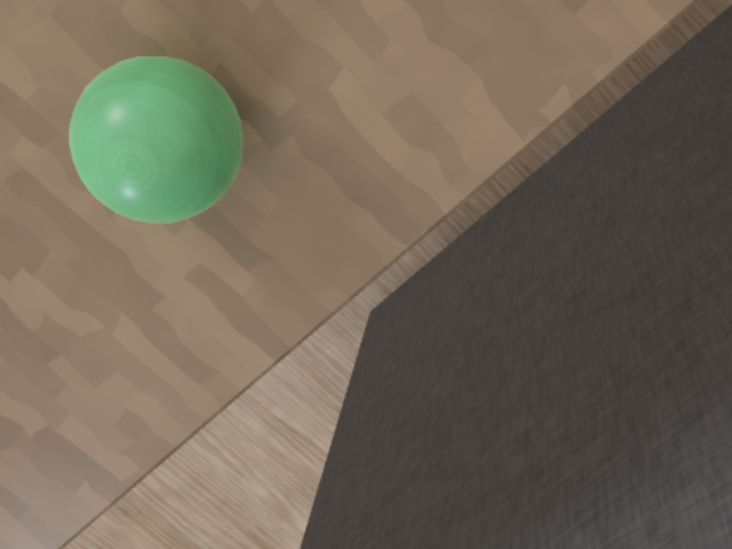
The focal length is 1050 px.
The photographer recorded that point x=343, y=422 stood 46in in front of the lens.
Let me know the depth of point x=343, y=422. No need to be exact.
46in

